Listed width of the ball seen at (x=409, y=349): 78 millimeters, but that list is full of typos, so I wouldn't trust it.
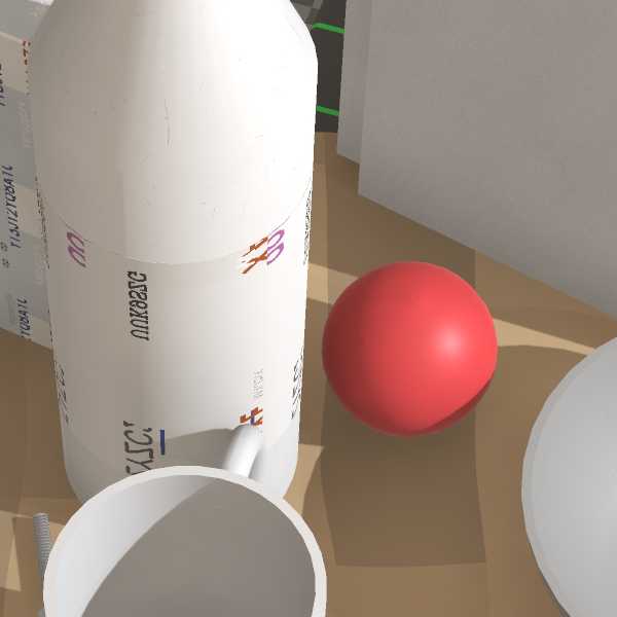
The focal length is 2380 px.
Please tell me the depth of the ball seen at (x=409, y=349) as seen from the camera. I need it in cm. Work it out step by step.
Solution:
True size ≈ 5.6 cm
Opposite edges: (322, 349), (497, 349)
Apparent size = 497 - 322 = 175 px
Depth = focal length * true size / apparent size = 2380 * 5.6 / 175 = 76.2 cm
